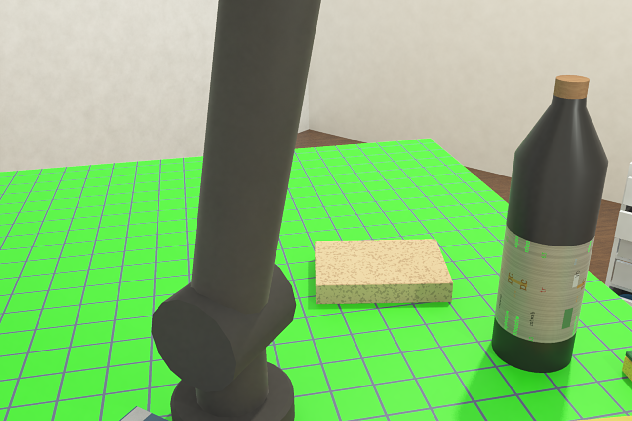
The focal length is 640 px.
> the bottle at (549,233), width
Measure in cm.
8.5 centimetres
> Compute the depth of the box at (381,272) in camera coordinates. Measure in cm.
Roughly 83.7 centimetres.
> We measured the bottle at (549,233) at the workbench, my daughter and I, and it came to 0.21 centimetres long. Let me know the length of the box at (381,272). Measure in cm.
I make the box at (381,272) about 17.4 centimetres.
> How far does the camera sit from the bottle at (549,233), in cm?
62.6 centimetres.
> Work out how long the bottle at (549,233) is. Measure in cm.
I think there's been a mix-up: it looks like 31.6 centimetres, not 0.21 centimetres.
